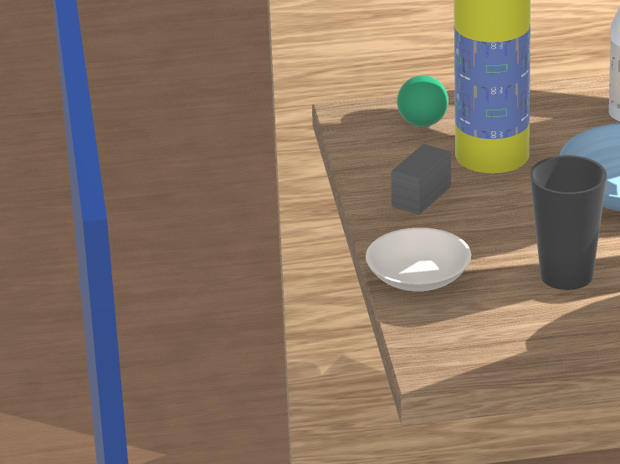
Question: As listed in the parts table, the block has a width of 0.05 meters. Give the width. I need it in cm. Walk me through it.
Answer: Physical span = 5.0 cm (from the question)
There's nothing to calculate: the width is 5.0 cm.
